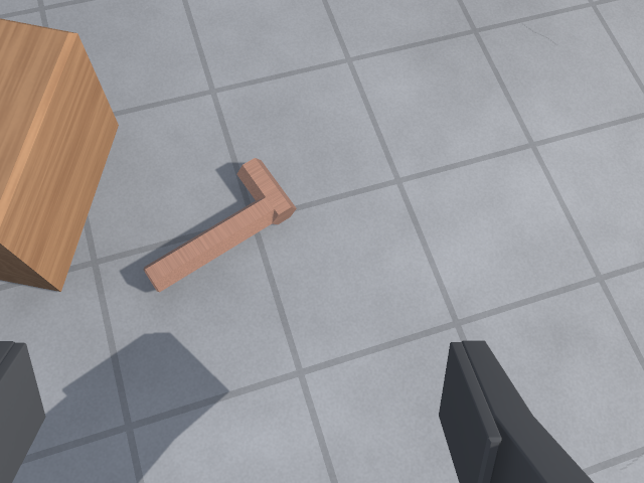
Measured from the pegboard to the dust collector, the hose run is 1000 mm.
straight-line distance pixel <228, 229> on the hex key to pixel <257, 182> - 17 mm
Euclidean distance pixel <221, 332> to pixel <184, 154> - 58 mm
